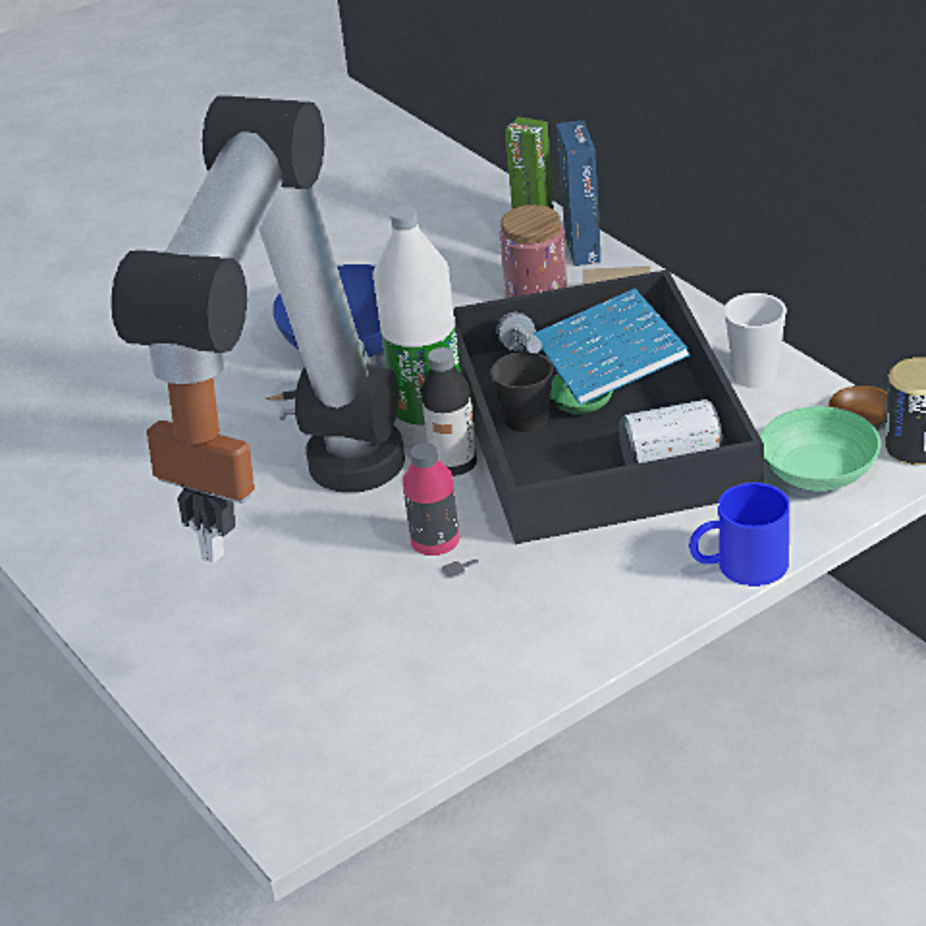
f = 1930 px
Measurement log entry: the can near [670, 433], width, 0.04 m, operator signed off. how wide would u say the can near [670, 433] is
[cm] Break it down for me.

Real size ≈ 4.0 cm (as stated)
So the width is 4.0 cm.
